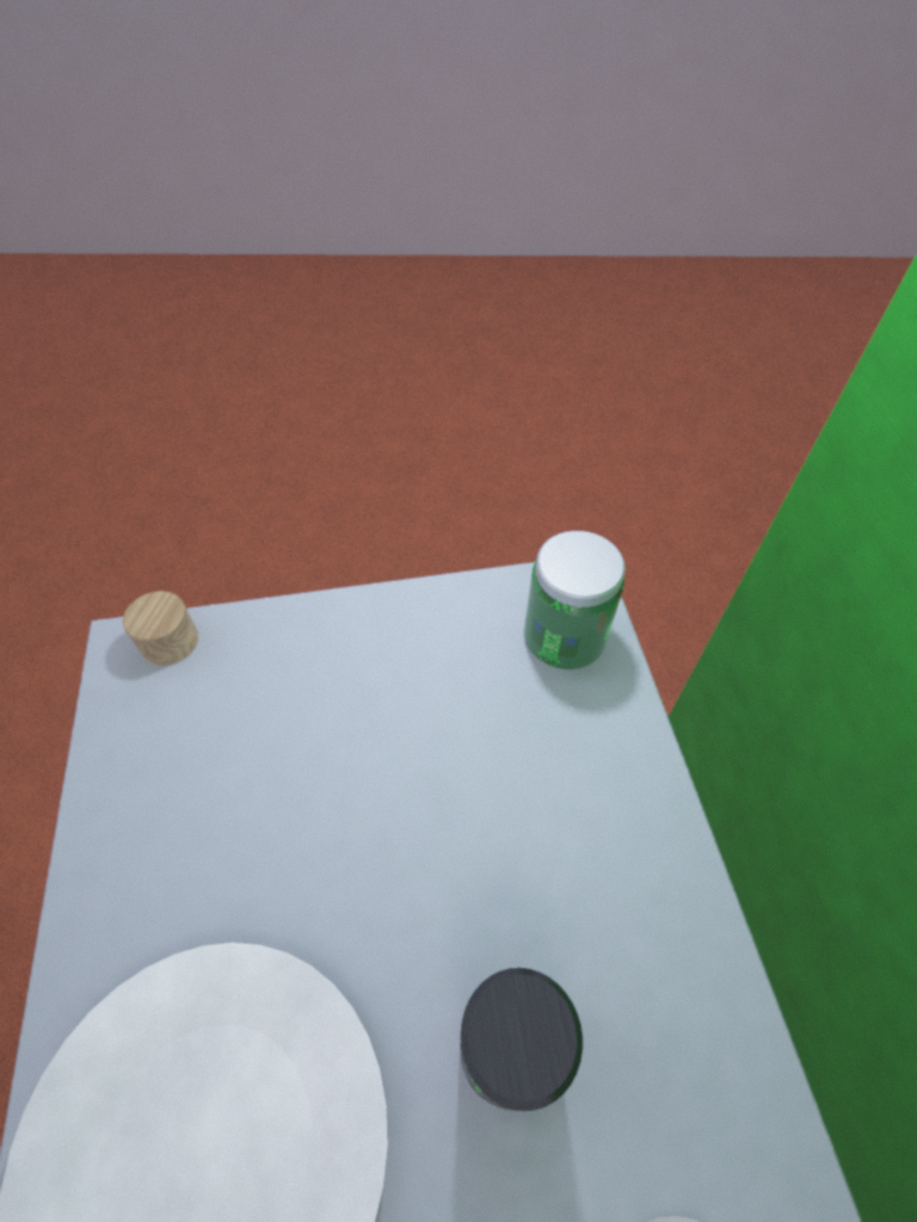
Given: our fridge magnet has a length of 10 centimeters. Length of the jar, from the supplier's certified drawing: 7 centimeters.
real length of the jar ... 7 centimeters
